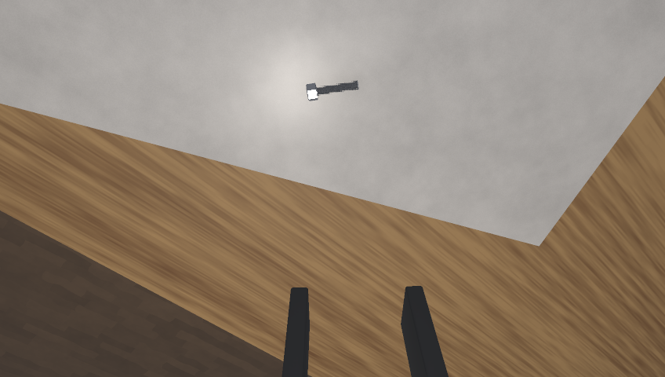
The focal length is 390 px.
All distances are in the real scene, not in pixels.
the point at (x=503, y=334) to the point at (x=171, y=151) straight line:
448mm
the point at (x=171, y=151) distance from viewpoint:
357mm
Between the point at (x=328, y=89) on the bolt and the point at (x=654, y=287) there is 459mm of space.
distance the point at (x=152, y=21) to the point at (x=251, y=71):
81mm
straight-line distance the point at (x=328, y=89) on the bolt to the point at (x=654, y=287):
459mm
